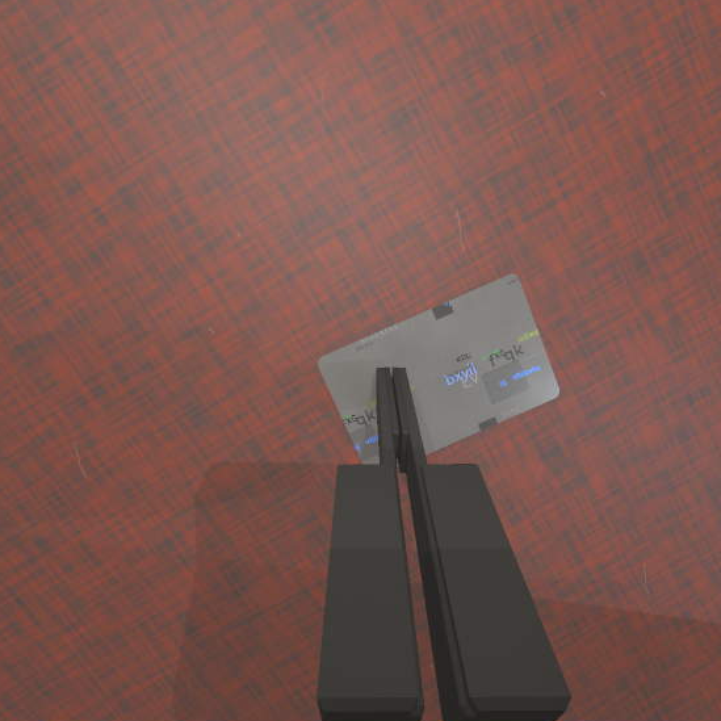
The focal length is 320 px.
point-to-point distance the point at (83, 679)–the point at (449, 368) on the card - 20.2 cm.
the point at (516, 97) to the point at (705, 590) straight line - 22.6 cm.
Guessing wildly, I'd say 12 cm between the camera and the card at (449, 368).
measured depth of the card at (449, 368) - 12.7 cm.
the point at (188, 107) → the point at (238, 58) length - 2.5 cm.
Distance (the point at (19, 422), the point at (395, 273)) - 15.6 cm.
